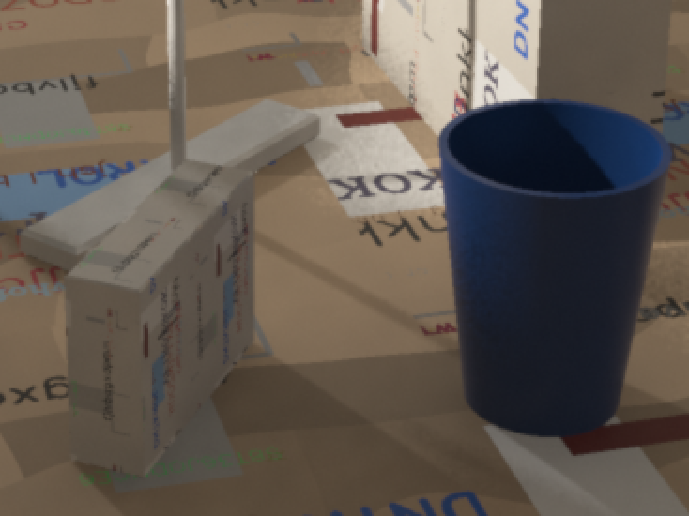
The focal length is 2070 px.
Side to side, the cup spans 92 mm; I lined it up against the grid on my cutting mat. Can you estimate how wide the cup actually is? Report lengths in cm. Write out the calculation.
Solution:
Physical size = 9.2 cm (as stated)
So the width is 9.2 cm.
